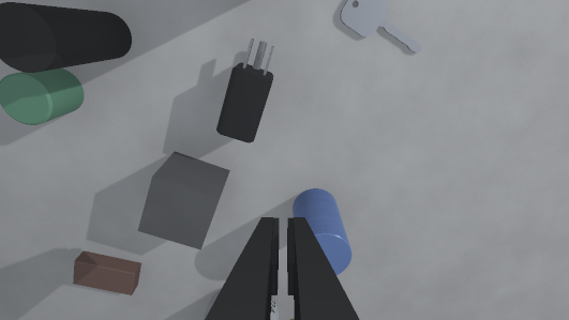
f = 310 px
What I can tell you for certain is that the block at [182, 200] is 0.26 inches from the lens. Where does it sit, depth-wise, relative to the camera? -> 0.26 inches can't be right. It looks like about 8 inches.
